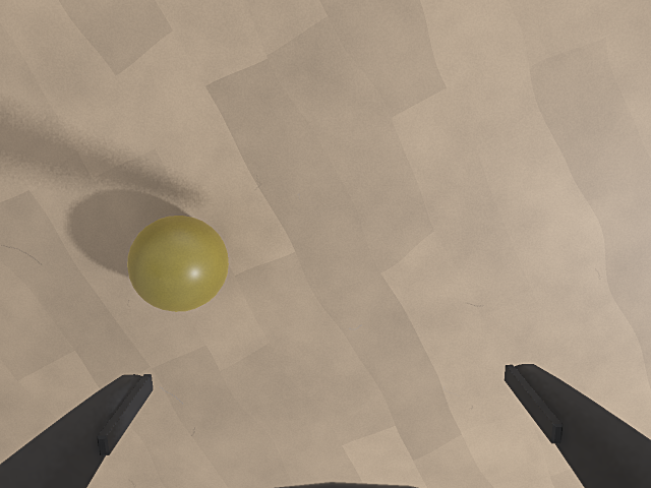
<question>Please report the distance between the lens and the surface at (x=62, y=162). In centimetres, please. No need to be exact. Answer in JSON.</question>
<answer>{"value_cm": 23}</answer>
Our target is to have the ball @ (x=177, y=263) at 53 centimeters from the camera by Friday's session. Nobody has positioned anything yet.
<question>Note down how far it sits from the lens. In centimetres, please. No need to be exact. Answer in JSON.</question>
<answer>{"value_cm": 19}</answer>
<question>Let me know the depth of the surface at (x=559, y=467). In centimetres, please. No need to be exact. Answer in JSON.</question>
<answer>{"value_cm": 27}</answer>
